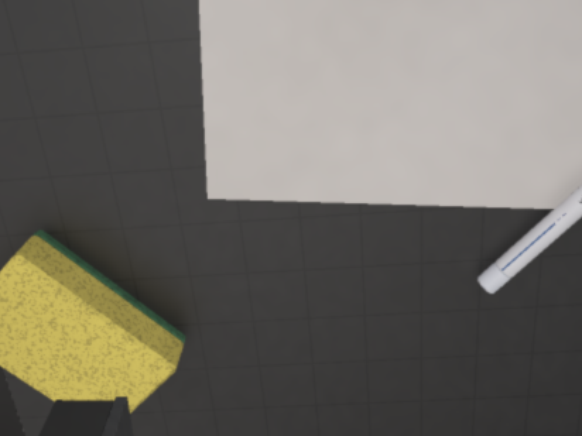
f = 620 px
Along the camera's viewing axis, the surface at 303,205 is 332 mm out.
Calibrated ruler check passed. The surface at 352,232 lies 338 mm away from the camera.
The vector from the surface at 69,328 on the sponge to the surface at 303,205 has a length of 142 mm.
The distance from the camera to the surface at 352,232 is 338 mm.
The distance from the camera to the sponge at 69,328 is 333 mm.
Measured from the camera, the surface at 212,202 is 334 mm away.
